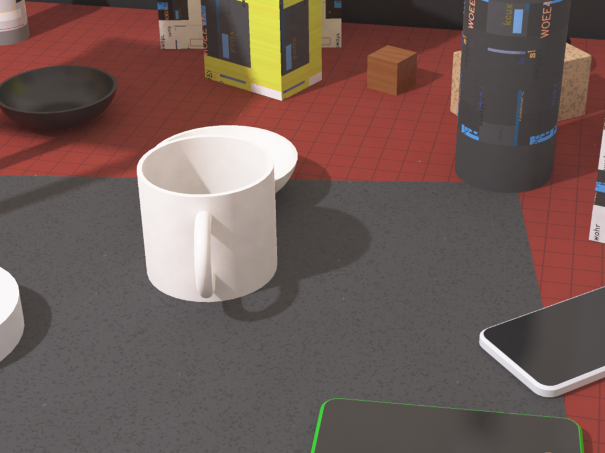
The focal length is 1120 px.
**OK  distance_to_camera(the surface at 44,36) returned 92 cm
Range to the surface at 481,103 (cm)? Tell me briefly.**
65 cm.

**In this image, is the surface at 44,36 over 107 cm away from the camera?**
no

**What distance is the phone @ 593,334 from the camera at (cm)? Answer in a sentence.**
The camera is 54 cm from the phone @ 593,334.

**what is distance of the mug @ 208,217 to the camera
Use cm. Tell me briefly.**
55 cm from the camera.

